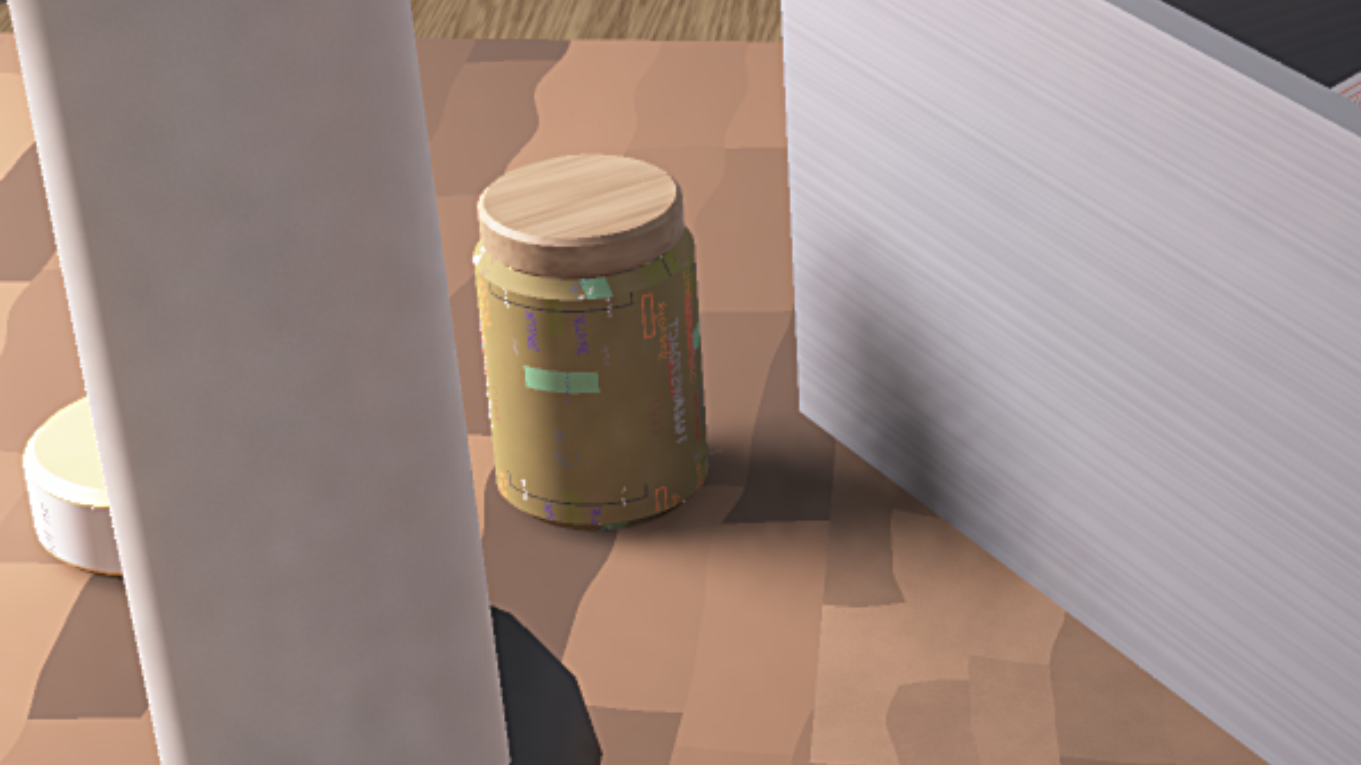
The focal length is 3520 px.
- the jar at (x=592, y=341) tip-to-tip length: 127 mm
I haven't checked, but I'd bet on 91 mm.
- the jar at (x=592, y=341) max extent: 127 mm
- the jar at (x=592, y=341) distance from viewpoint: 1174 mm
